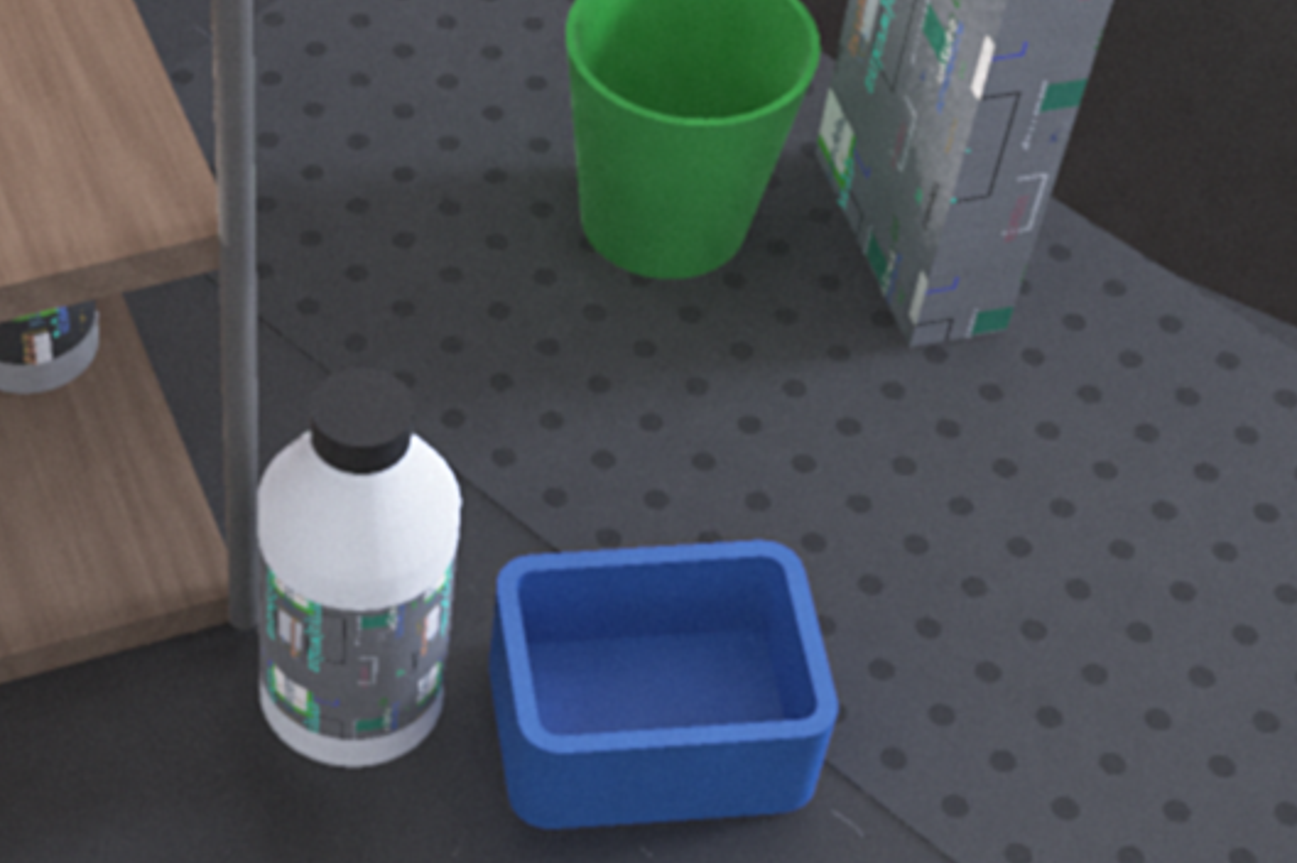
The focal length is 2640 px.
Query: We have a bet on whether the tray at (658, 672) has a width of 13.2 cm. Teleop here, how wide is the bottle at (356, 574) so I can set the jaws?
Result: Around 5.9 cm.
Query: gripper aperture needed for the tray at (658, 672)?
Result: Around 10.5 cm.
